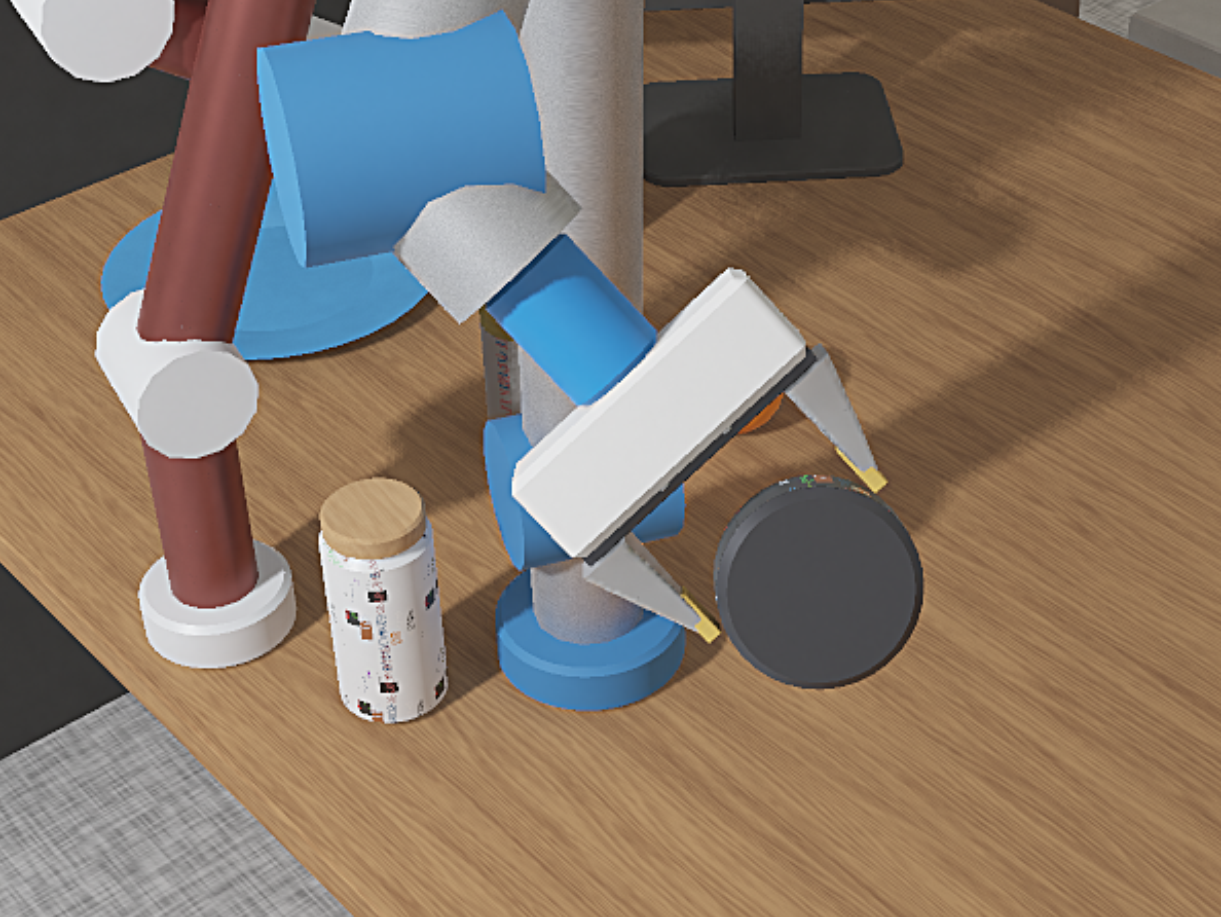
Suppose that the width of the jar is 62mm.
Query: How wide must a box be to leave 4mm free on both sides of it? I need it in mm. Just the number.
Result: 70
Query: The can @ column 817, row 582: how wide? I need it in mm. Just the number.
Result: 84
